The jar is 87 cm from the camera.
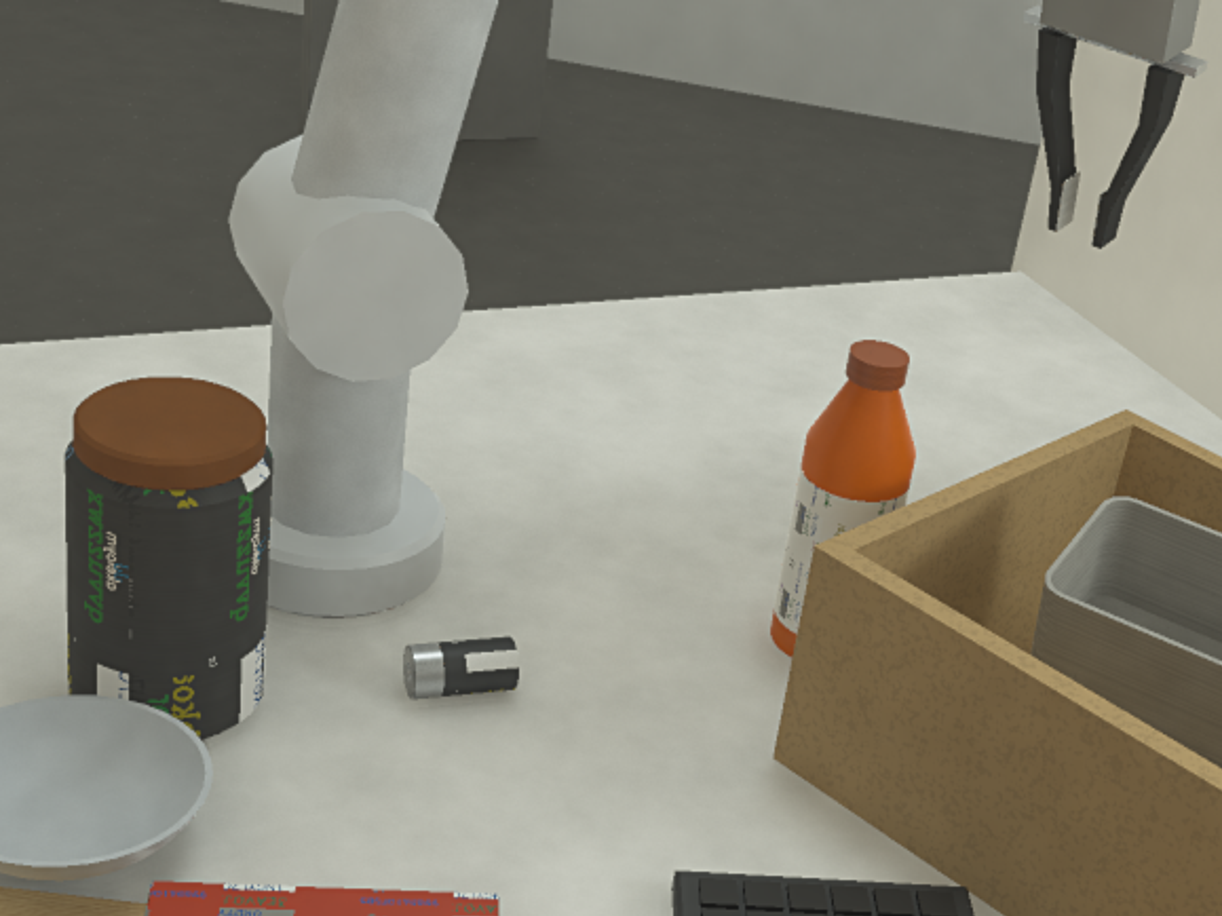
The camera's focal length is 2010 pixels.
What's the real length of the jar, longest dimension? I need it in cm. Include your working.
Distance = 87.0 cm, as given
Endpoints: (159, 708), (173, 377)
Size in pixels = sqrt((173 - 159)^2 + (708 - 377)^2) = 331 px
True size = distance * size in pixels / focal length = 87.0 * 331 / 2010 = 14.3 cm
